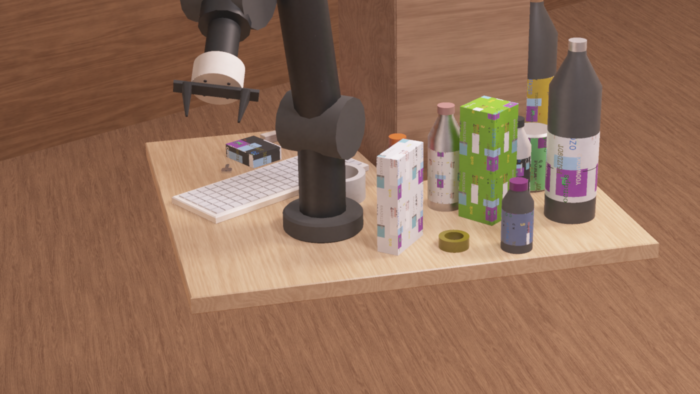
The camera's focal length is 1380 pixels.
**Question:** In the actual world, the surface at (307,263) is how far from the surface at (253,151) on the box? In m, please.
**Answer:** 0.46 meters

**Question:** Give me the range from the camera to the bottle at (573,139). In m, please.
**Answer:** 2.29 meters

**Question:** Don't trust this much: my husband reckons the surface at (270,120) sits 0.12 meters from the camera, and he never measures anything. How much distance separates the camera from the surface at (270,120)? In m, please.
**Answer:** 5.06 meters

